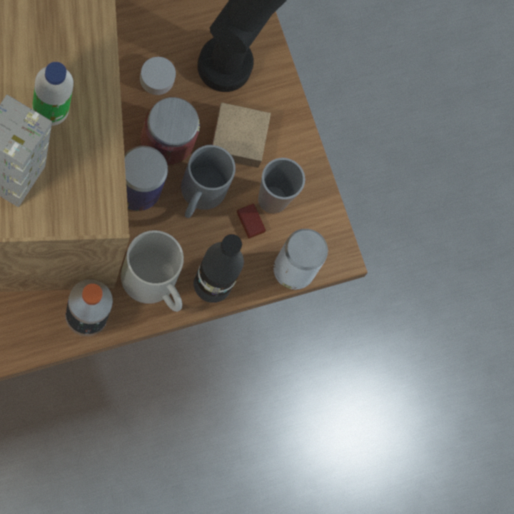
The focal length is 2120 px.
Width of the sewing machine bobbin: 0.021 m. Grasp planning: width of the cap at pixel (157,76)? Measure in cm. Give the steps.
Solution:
Depth ≈ 338.4 cm
Endpoints: (140, 76), (175, 76)
Apparent span = 175 − 140 = 35 px
Physical span = depth × apparent span ÷ focal length = 338.4 × 35 ÷ 2120 = 5.6 cm
